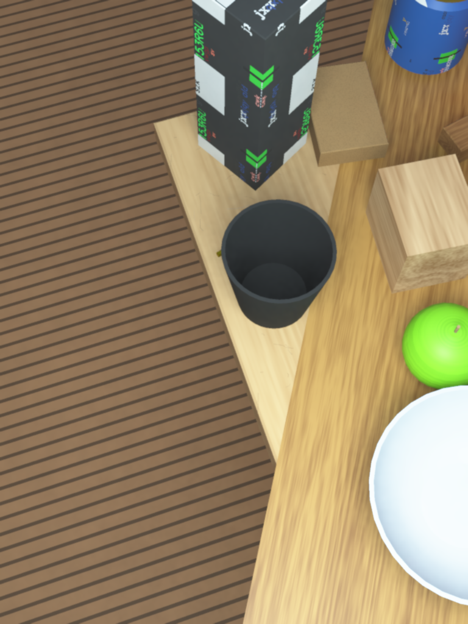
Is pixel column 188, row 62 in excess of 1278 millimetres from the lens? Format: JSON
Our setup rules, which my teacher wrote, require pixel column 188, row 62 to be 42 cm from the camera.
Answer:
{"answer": true}
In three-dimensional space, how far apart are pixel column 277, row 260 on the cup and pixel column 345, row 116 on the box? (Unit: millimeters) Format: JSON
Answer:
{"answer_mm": 146}
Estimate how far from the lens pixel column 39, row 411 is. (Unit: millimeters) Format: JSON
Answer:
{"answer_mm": 1504}
